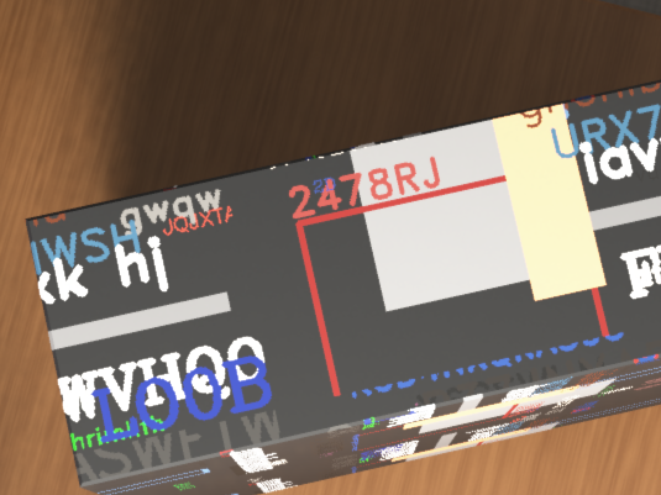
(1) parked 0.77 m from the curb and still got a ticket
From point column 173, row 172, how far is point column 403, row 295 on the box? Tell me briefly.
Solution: That's roughly 0.229 m.
